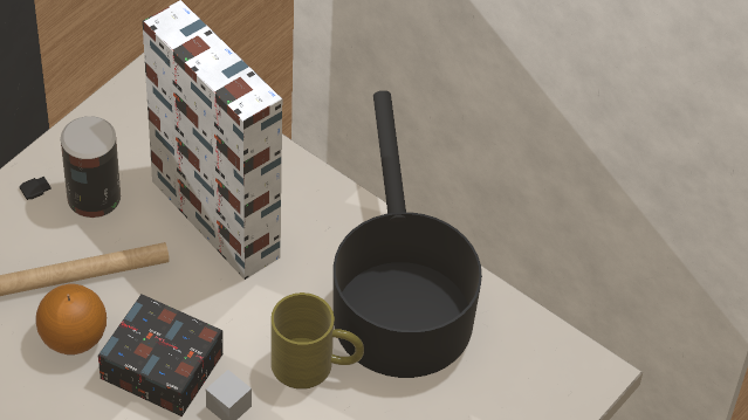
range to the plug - 2.5 meters.
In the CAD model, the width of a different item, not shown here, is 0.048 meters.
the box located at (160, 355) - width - 0.1 meters.
